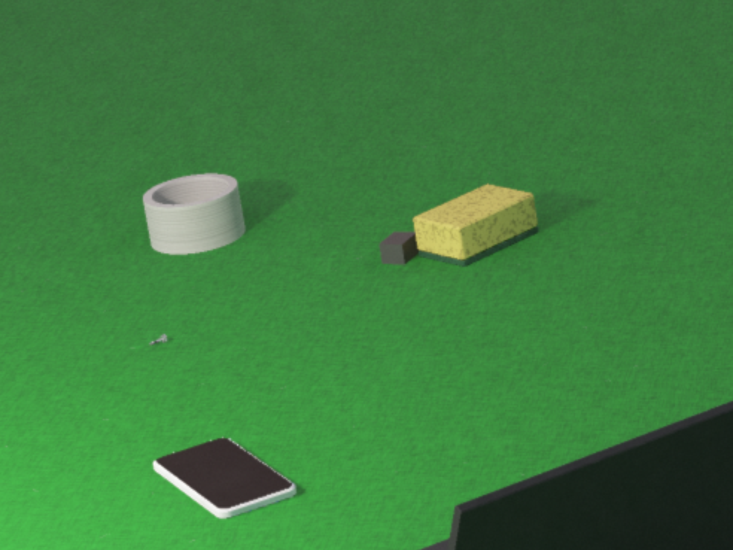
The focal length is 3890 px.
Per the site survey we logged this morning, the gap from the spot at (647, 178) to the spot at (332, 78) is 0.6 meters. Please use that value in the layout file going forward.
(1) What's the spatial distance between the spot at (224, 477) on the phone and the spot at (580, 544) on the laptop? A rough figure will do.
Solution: 0.5 meters
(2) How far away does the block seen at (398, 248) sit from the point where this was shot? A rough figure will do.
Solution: 3.8 meters
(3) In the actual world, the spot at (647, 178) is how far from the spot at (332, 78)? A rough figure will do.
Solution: 0.6 meters
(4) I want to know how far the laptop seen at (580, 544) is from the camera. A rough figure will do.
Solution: 2.9 meters
